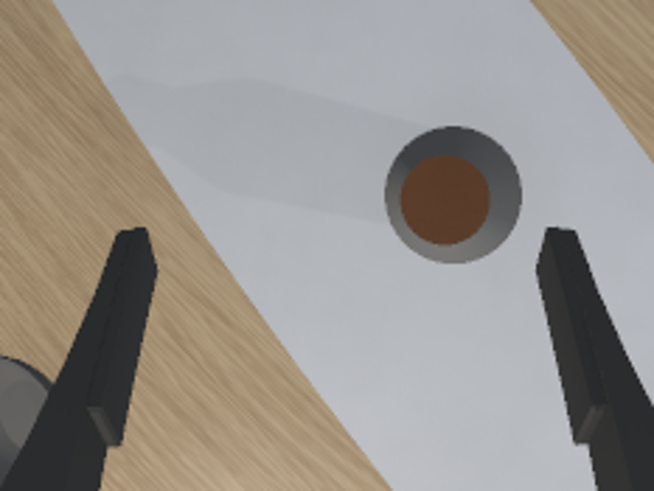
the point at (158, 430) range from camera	46.9 centimeters
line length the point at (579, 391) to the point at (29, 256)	45.4 centimeters
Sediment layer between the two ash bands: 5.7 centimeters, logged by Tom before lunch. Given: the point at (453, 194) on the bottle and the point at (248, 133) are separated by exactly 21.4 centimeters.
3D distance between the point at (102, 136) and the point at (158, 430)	19.1 centimeters
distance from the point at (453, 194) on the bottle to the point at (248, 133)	21.4 centimeters
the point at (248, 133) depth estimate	42.6 centimeters
